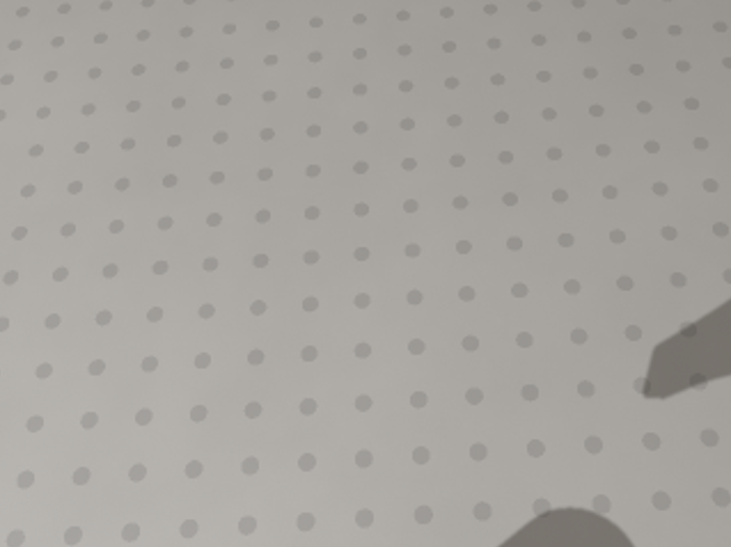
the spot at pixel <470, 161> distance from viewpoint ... 268 millimetres.
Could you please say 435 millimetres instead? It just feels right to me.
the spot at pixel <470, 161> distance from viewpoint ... 268 millimetres.
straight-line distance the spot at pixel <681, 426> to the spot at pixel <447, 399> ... 76 millimetres.
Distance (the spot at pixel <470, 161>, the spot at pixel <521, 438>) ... 107 millimetres.
